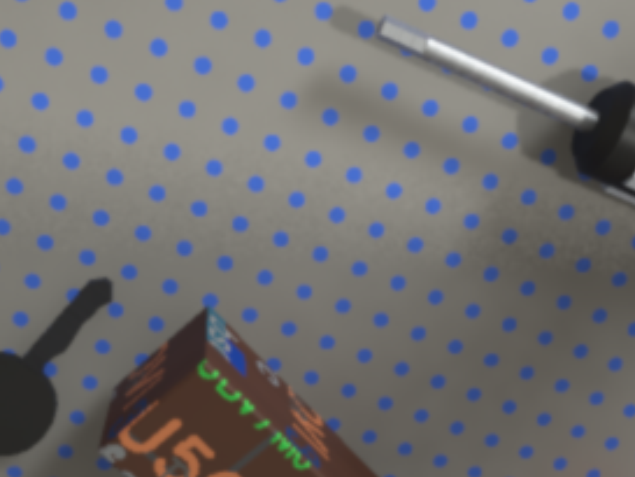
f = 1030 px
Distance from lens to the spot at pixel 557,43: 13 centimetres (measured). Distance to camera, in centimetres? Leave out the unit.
13

